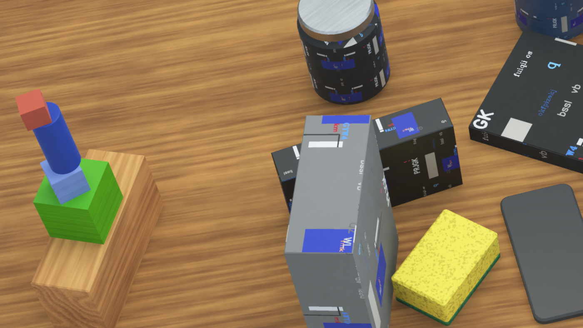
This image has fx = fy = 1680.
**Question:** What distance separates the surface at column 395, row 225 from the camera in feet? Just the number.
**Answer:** 5.3

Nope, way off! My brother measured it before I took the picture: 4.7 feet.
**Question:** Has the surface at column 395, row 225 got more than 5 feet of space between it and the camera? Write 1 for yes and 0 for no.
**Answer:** 0

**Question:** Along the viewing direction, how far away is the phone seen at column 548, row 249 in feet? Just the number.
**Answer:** 4.5

